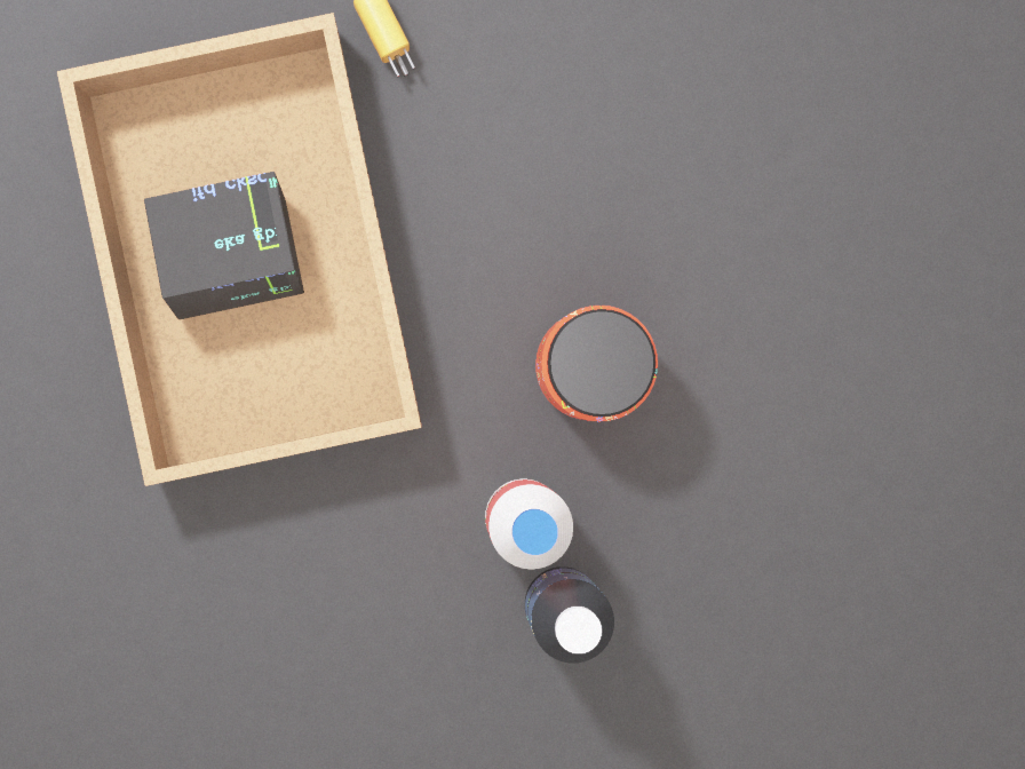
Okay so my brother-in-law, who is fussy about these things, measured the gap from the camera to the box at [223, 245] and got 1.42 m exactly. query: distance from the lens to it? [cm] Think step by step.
Distance from the camera = 142.0 cm (from the question)
There's nothing to calculate: the depth is 142.0 cm.
